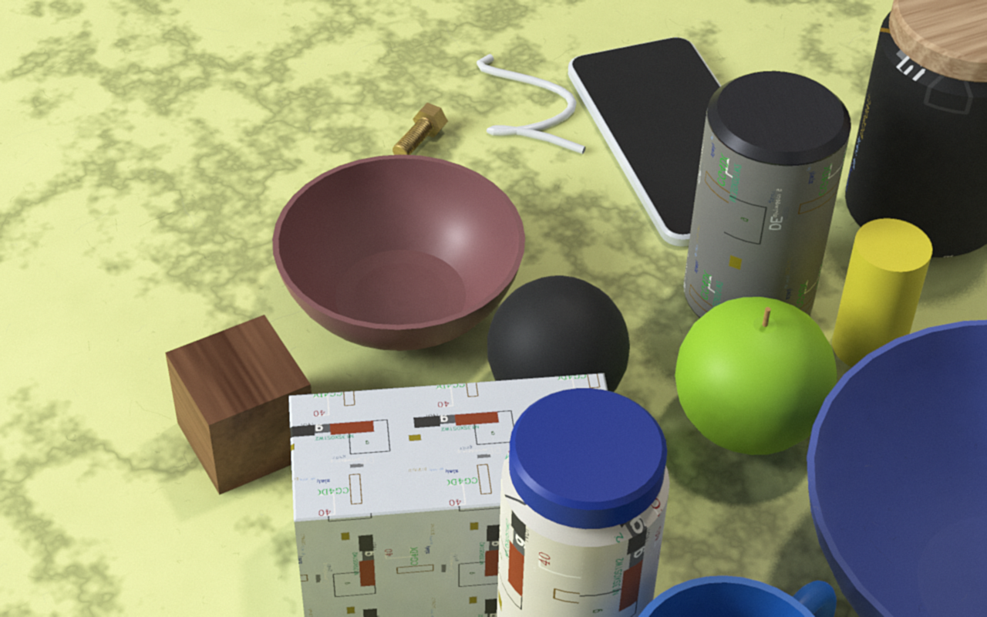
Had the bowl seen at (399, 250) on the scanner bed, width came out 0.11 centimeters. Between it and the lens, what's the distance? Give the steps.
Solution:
0.11 centimeters can't be right, so I'll go by the picture.
True size: about 12.1 cm
Opposite edges: (273, 252), (523, 252)
Size in pixels = 523 - 273 = 250 px
Focal length: about 1750 px
Depth = focal length * true size / size in pixels = 1750 * 12.1 / 250 = 84.7 cm
